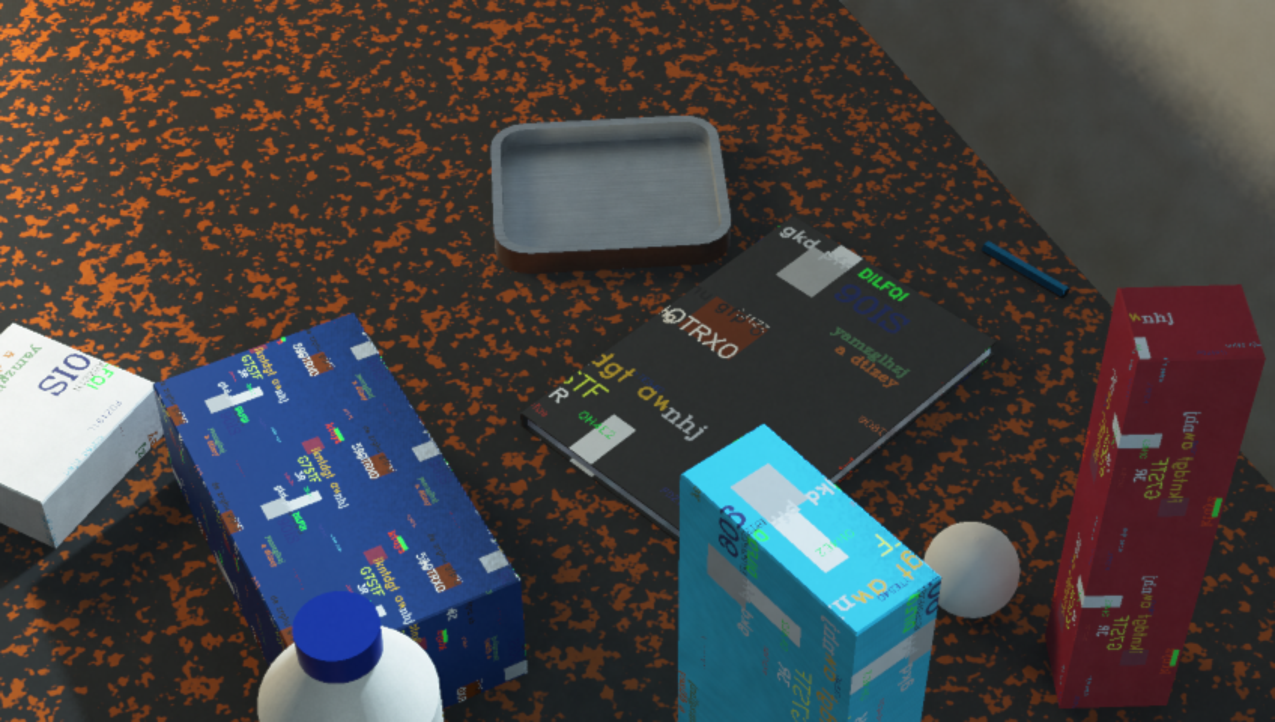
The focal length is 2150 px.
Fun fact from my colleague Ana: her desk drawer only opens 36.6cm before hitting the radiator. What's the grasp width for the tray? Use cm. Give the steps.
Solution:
Distance: about 107.2 cm
Edges: (493, 200), (724, 188)
Size in the image = sqrt((724 - 493)^2 + (200 - 188)^2) = 231 px
True size = distance * size in the image / focal length = 107.2 * 231 / 2150 = 11.5 cm
